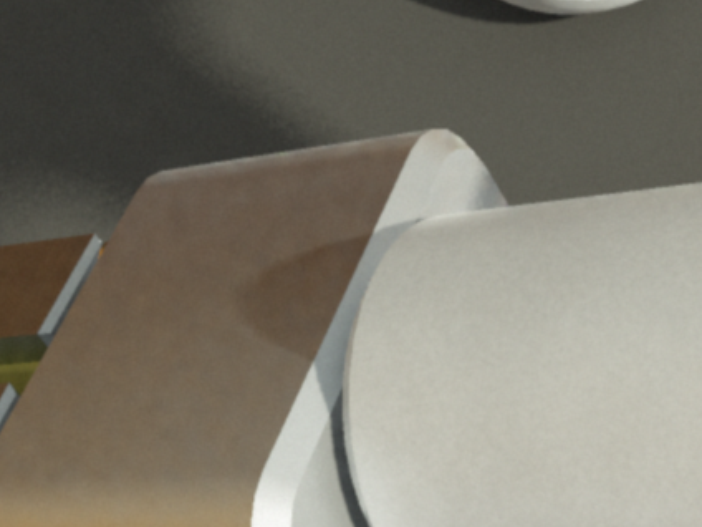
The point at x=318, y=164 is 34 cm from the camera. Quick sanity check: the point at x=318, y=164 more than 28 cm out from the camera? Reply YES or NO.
YES

